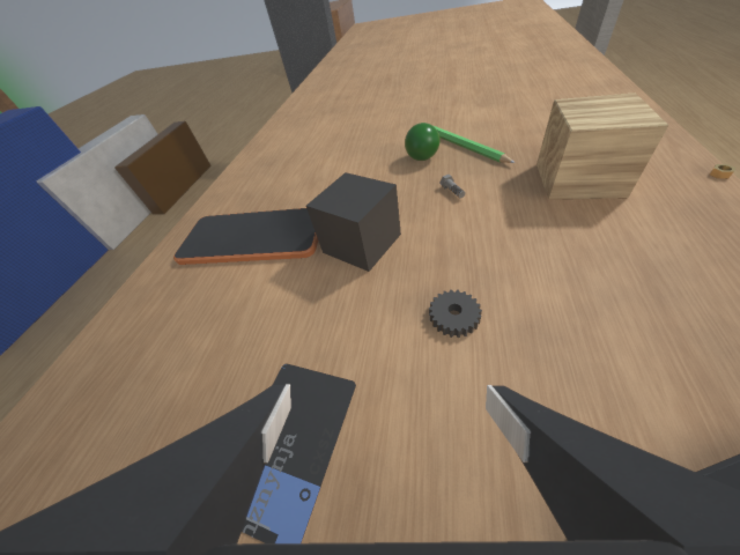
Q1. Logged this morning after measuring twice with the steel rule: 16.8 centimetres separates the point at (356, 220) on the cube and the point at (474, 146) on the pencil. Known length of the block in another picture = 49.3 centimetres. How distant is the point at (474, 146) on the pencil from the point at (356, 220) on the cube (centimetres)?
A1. 16.8 centimetres

